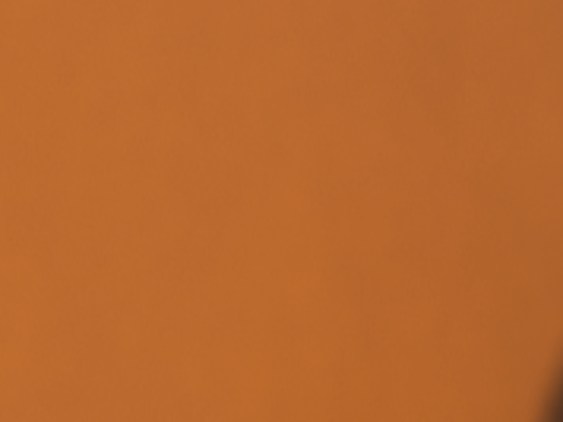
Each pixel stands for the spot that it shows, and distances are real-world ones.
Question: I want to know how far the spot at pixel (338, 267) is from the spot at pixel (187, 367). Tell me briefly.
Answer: About 49mm.

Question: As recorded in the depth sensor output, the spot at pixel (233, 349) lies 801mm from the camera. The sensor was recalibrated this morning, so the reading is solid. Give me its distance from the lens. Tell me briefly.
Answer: 801mm.

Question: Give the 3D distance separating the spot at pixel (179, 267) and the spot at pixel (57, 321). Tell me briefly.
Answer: Straight line: 35mm.

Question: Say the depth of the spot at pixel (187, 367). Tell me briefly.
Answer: That's 789mm.

